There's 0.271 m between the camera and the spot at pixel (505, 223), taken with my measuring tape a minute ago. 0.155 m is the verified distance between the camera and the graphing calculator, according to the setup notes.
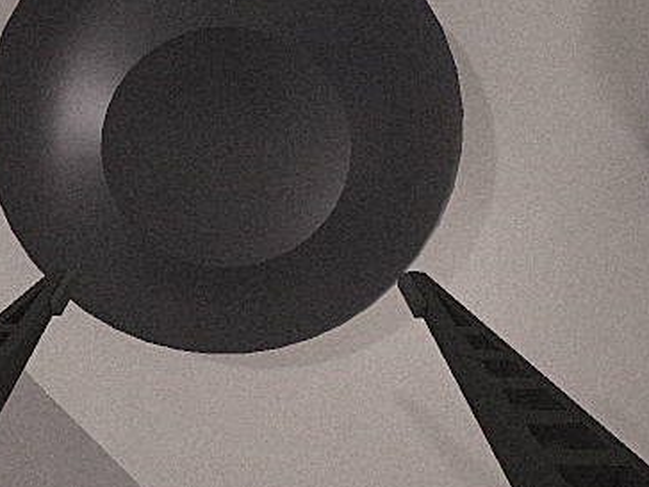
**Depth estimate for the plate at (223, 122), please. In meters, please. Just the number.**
0.211

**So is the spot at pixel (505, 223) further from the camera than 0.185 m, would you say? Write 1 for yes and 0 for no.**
1

